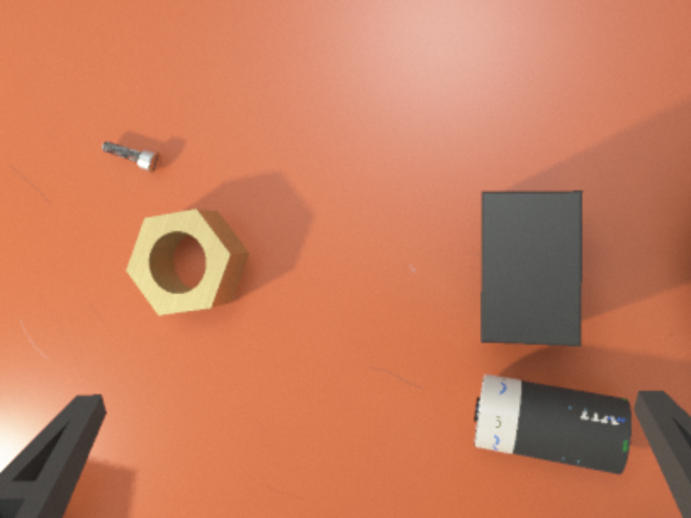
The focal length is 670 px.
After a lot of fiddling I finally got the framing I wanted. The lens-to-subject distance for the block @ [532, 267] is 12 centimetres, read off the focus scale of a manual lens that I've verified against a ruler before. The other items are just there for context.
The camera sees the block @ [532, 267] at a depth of 12 centimetres.
